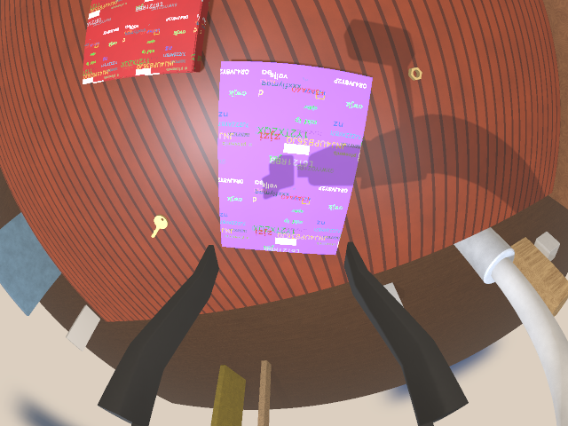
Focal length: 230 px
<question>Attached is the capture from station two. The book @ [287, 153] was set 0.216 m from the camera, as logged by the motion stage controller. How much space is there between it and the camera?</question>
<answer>0.216 m.</answer>
